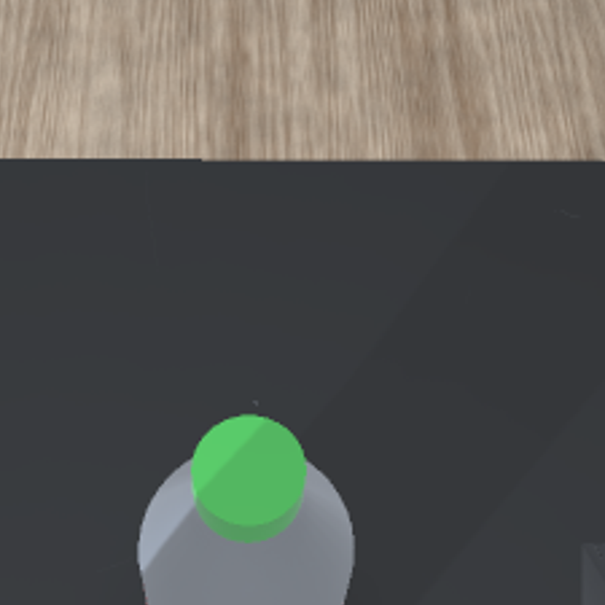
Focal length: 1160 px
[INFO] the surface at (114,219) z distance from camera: 58.1 cm.
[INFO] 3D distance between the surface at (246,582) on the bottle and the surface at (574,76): 135.5 cm.
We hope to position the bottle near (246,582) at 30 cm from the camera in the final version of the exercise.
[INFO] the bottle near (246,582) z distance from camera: 32.8 cm.
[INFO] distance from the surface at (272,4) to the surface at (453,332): 114.4 cm.
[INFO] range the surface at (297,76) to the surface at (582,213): 99.4 cm.
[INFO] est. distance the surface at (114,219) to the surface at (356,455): 17.1 cm.
